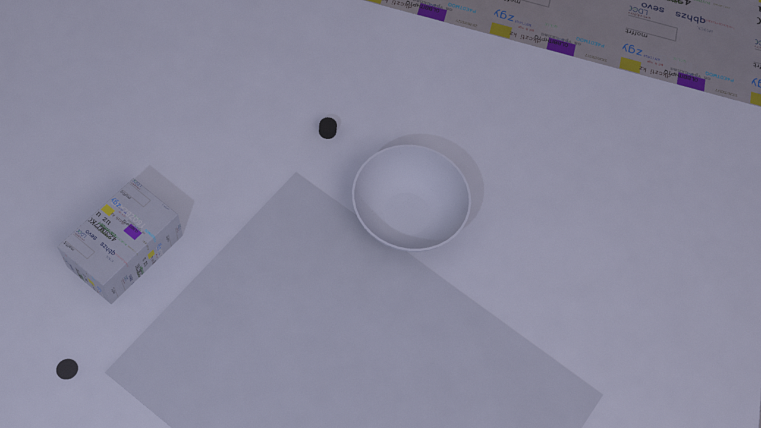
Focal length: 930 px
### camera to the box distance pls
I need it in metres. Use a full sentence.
The depth at the box is 1.132 m.

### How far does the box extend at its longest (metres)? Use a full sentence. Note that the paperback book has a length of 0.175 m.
Along its longest axis, the box measures 0.134 m.

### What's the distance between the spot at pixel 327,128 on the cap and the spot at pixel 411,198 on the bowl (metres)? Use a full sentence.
The 3D distance between the spot at pixel 327,128 on the cap and the spot at pixel 411,198 on the bowl comes to 0.152 m.

